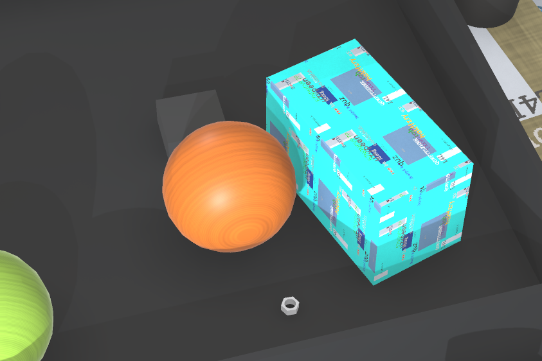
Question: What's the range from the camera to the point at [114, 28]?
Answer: about 1045mm

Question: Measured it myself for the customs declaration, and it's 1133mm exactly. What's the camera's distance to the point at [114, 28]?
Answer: 1133mm

